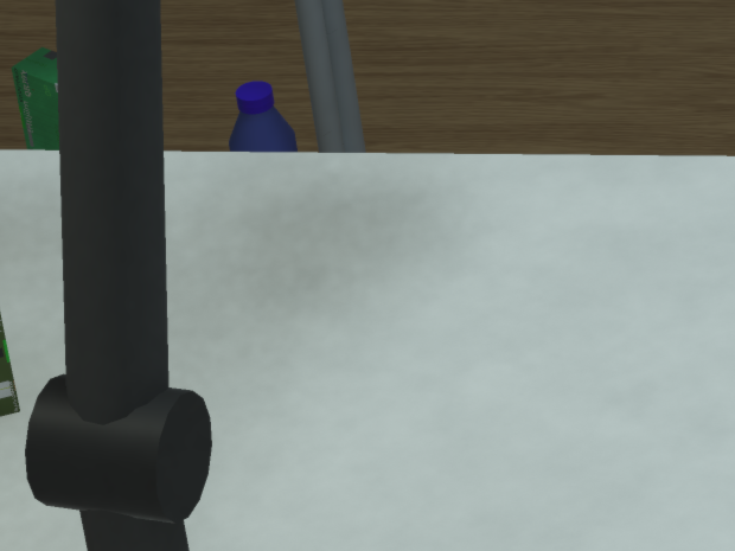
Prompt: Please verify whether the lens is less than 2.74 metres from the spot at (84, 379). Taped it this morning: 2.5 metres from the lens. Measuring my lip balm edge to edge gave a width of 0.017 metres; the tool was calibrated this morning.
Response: yes

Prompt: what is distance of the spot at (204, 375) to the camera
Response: That's 2.83 metres.

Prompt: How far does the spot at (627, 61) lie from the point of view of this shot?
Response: The camera is 4.37 metres from the spot at (627, 61).

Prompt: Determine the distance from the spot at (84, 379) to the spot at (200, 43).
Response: 2 metres

